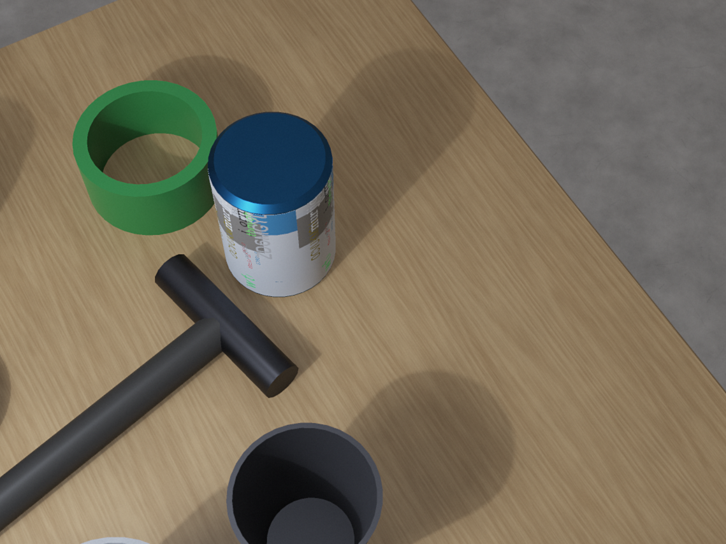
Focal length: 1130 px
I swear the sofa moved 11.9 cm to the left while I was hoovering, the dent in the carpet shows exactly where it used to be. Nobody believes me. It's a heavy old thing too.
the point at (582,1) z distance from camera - 187.6 cm
